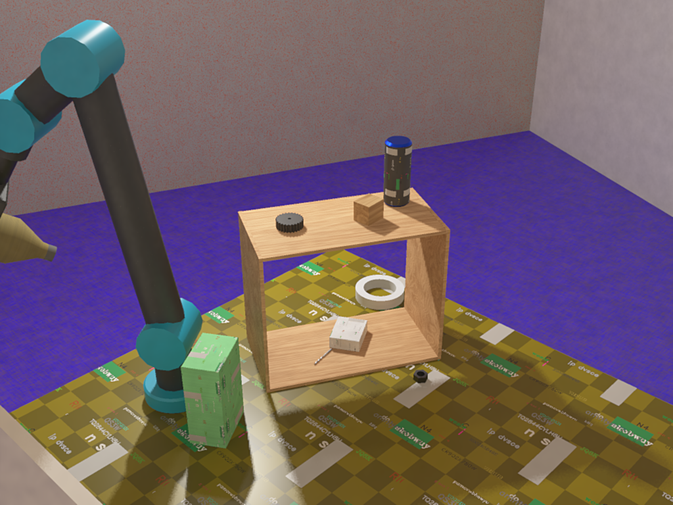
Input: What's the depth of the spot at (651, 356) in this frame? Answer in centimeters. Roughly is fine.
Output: 297 centimetres
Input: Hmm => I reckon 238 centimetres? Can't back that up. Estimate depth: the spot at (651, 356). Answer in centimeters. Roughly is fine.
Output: 297 centimetres
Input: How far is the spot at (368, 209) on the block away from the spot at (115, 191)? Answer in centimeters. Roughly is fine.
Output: 47 centimetres
